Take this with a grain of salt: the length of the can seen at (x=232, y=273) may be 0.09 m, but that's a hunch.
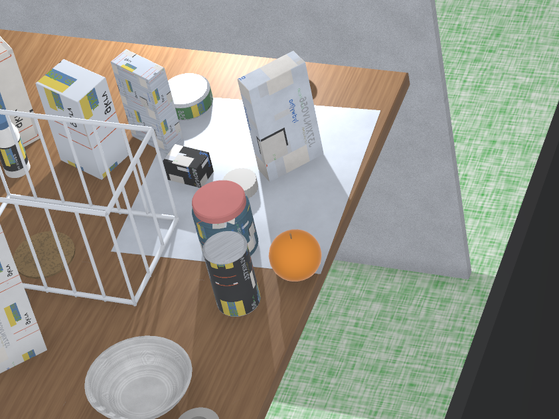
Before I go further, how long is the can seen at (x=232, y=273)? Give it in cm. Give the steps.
Distance from the camera ≈ 282.8 cm
Endpoints: (221, 231), (241, 315)
Size in the image = √((241 - 221)² + (315 - 231)²) = 86 px
Focal length ≈ 1930 px
Physical size = distance from the camera × size in the image / focal length = 282.8 × 86 / 1930 = 12.6 cm
